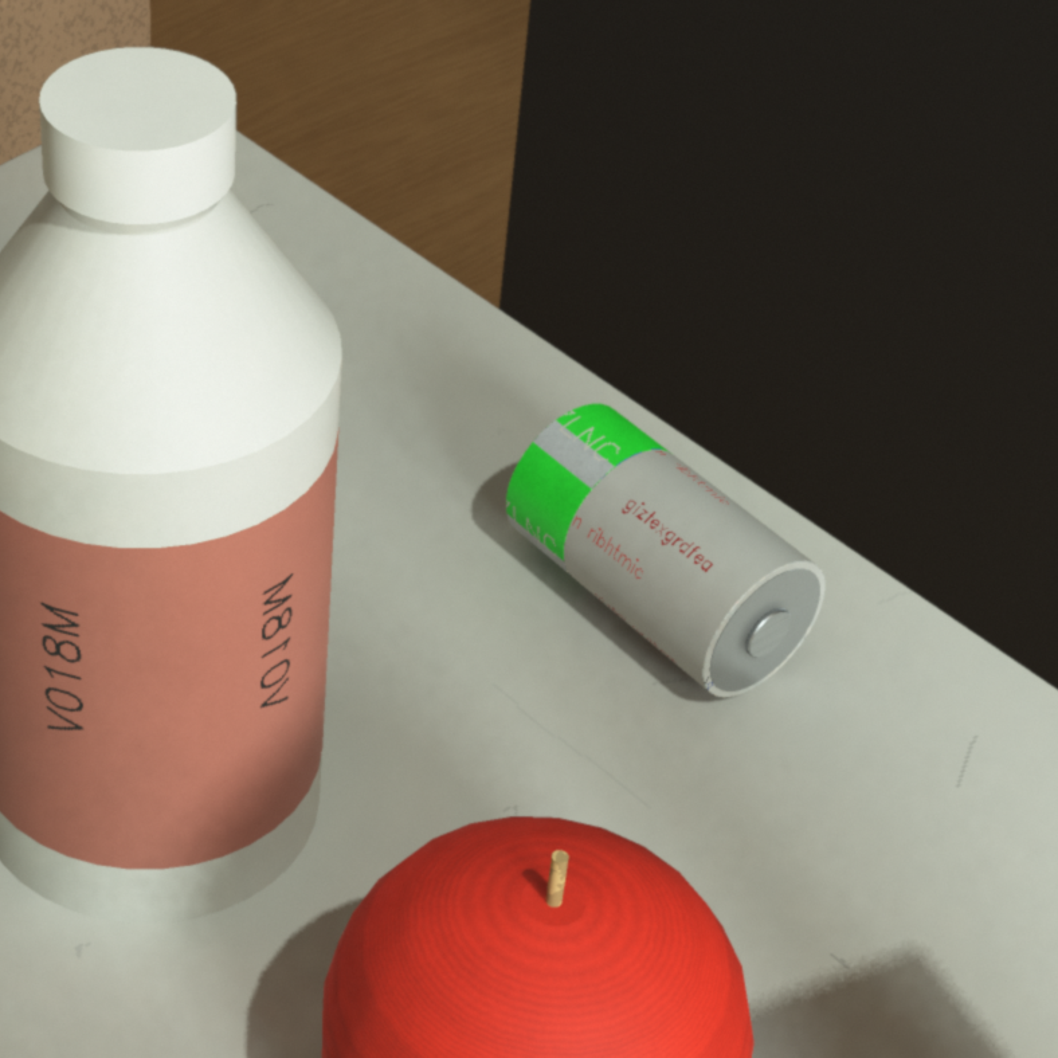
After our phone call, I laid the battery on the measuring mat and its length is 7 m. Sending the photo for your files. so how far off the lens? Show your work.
7 m can't be right, so I'll go by the picture.
Actual size ~ 6.8 cm
Endpoints: (528, 447), (794, 652)
Size in the image = sqrt((794 - 528)**2 + (652 - 447)**2) = 336 px
Focal length ~ 2470 px
Depth = focal length * actual size / size in the image = 2470 * 6.8 / 336 = 50.0 cm
